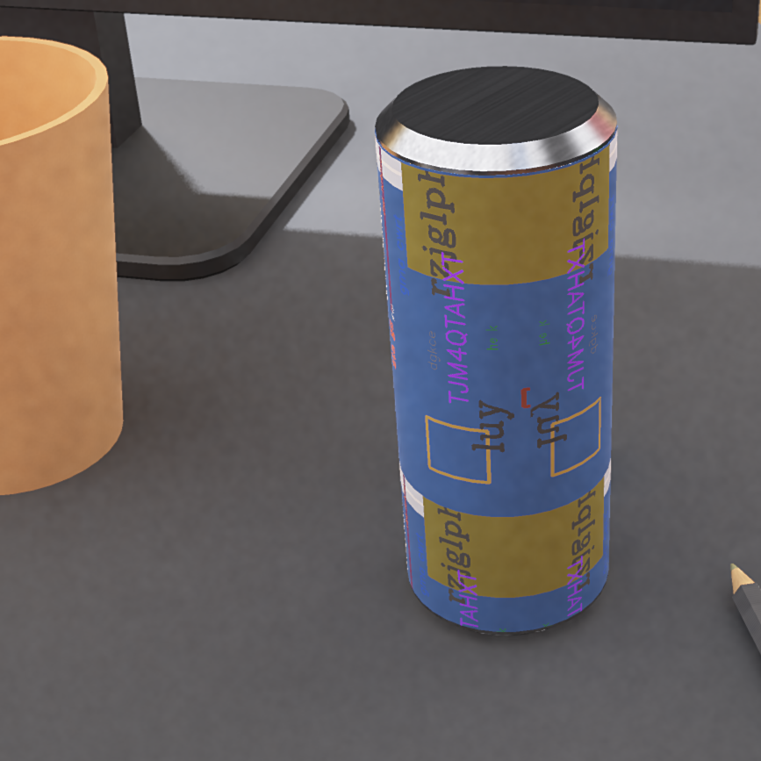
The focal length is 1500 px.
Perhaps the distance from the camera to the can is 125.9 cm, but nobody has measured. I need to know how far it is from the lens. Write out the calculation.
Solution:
Actual span ~ 5.1 cm
Opposite edges: (391, 350), (612, 350)
Span in the image = 612 - 391 = 221 px
Depth = focal length * actual span / span in the image = 1500 * 5.1 / 221 = 34.6 cm
